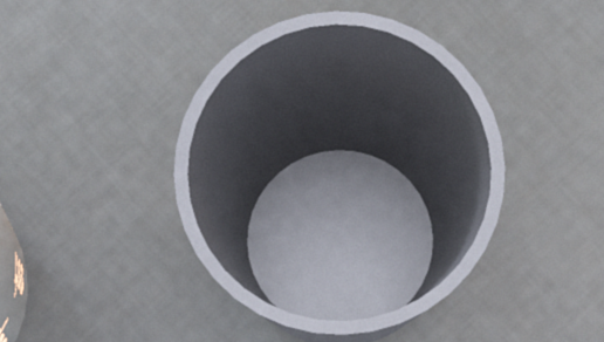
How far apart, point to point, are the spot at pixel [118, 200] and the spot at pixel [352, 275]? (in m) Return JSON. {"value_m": 0.061}
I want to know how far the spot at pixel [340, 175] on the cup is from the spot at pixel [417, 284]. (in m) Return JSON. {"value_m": 0.033}
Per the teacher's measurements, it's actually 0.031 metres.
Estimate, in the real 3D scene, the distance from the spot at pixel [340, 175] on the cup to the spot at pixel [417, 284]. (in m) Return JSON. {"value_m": 0.031}
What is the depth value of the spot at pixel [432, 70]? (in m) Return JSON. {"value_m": 0.704}
